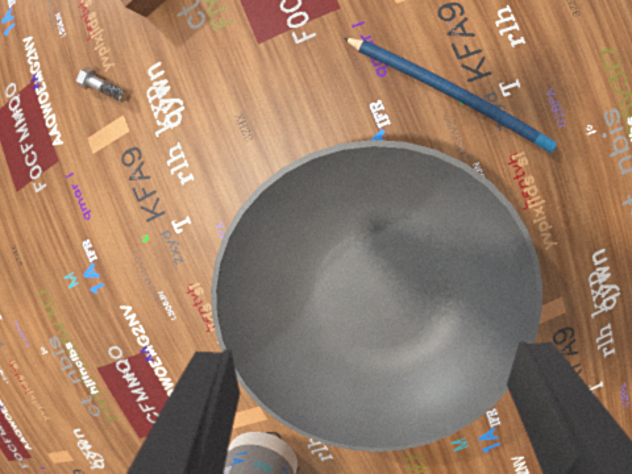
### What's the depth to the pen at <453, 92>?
219 mm

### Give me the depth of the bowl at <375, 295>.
251 mm

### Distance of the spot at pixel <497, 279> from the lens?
224 mm

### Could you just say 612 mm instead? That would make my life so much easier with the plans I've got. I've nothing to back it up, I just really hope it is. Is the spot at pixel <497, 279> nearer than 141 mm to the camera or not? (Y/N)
N

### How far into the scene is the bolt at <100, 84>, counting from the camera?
241 mm

